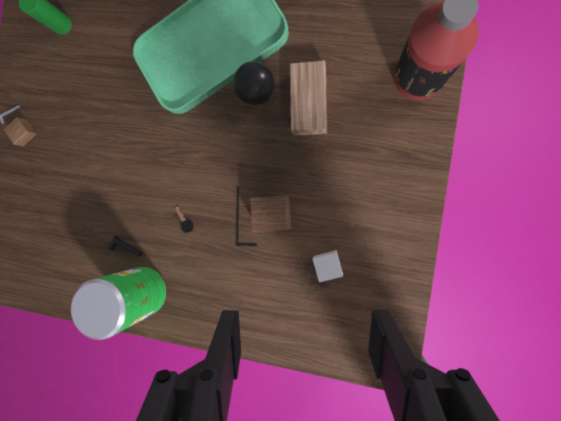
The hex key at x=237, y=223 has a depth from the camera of 50.6cm.
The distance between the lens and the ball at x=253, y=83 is 45.2cm.
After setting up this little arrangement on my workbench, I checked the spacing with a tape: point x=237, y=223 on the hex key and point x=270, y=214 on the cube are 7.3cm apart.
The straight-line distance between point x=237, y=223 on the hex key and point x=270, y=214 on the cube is 7.3cm.
